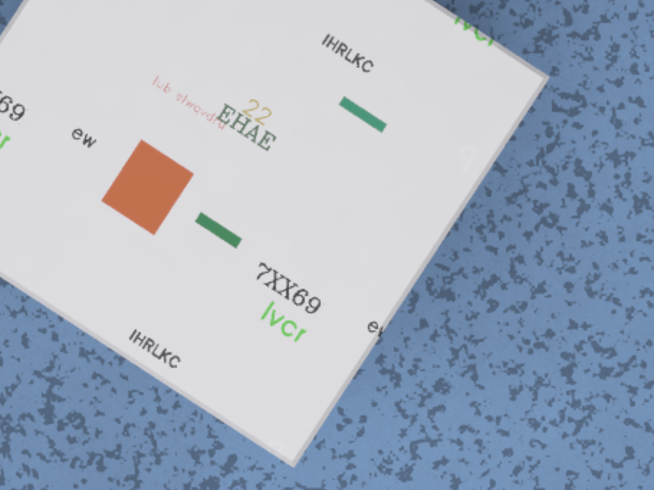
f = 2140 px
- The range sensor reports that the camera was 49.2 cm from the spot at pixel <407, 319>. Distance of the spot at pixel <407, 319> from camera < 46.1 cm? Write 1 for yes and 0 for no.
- 0
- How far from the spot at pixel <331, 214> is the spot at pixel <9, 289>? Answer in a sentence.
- I get 15.3 cm.
